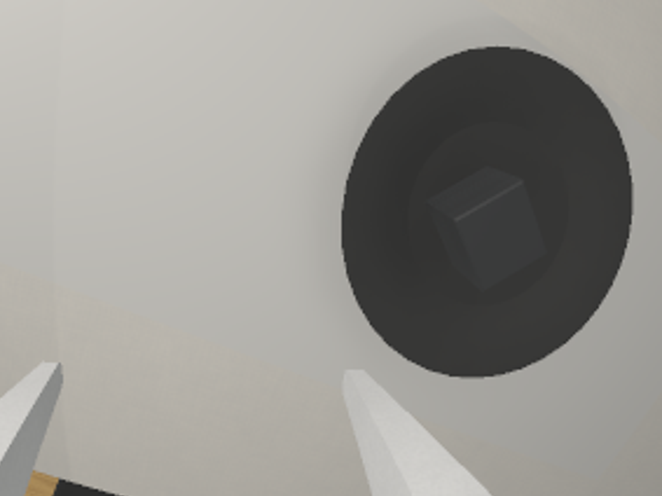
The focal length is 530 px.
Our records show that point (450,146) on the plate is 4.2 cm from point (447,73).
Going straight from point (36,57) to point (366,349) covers 25.3 cm.
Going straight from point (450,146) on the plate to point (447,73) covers 4.2 cm.
